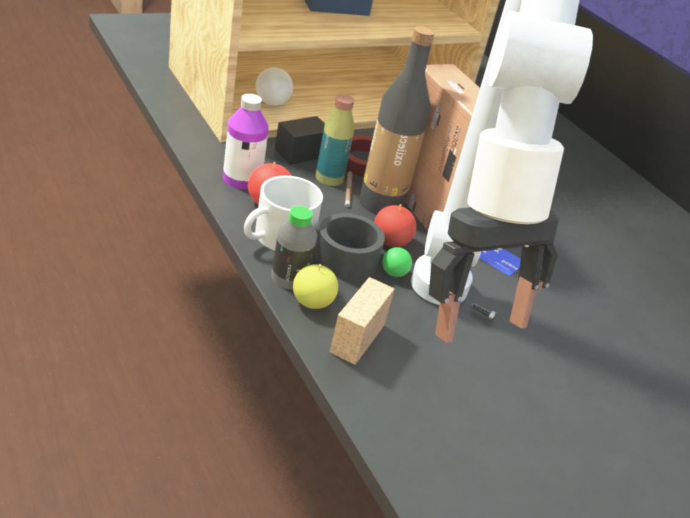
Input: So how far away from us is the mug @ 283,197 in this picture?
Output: about 1205 mm
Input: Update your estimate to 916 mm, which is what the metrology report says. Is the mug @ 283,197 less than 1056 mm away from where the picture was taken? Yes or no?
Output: yes
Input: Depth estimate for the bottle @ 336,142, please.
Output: about 970 mm
